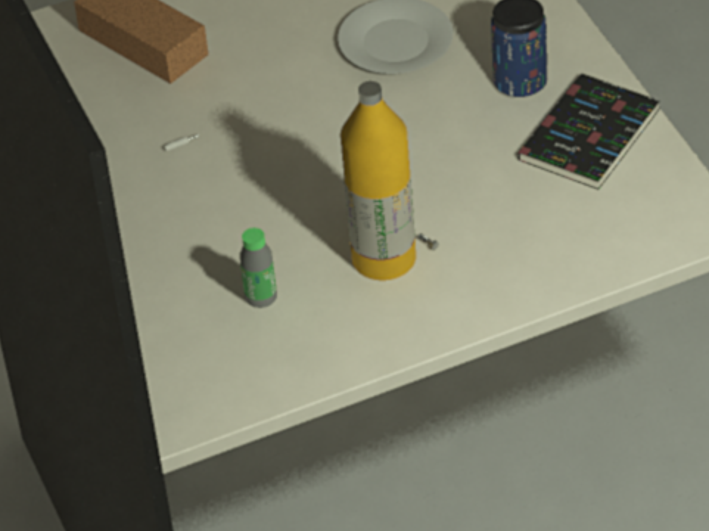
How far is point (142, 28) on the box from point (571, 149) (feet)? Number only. 2.2
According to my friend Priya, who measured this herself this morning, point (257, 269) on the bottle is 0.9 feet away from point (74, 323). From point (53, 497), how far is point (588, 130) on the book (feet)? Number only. 4.4
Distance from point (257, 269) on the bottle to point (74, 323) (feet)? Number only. 0.9
